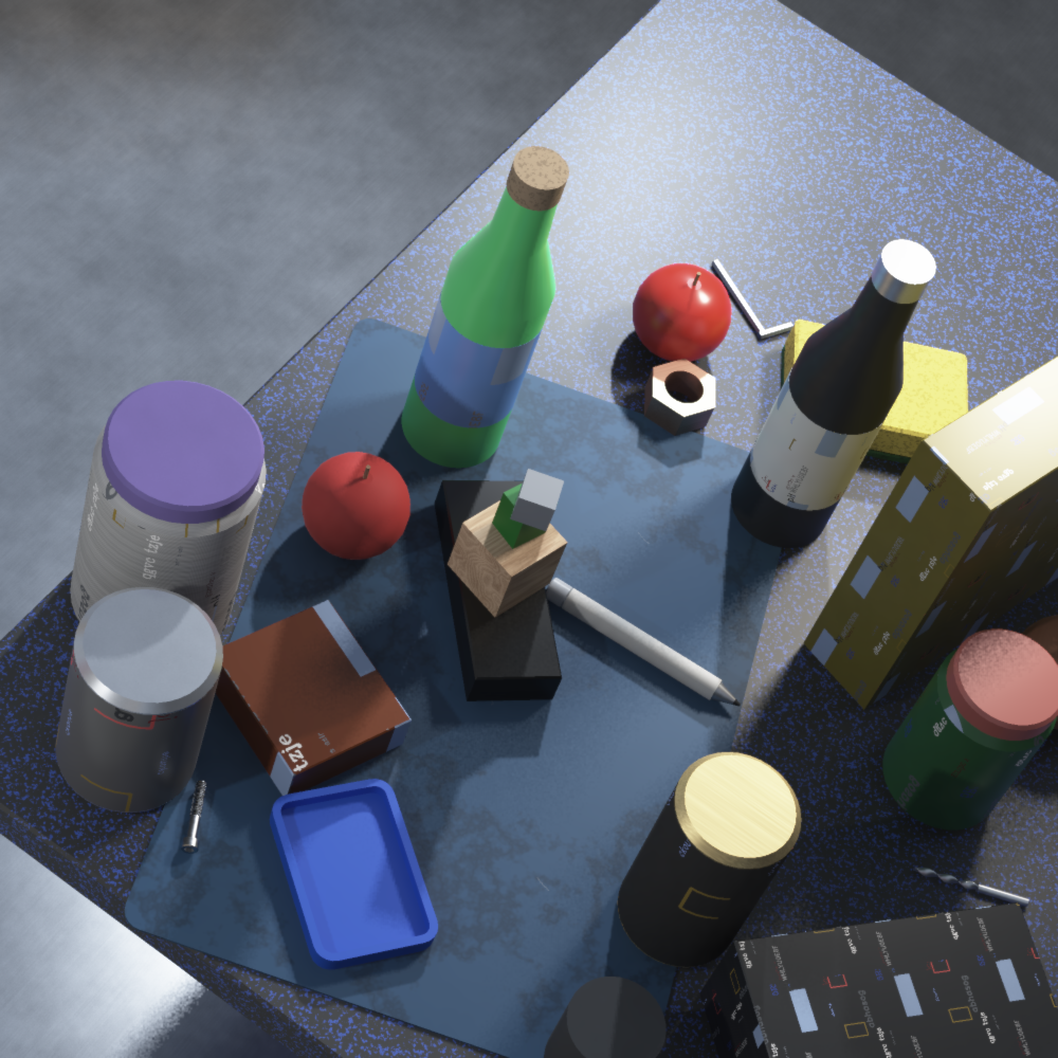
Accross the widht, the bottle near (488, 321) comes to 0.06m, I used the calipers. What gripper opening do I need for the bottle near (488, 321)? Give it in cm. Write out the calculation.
True size = 6.0 cm (given)
No estimate is needed, so the answer is 6.0 cm.
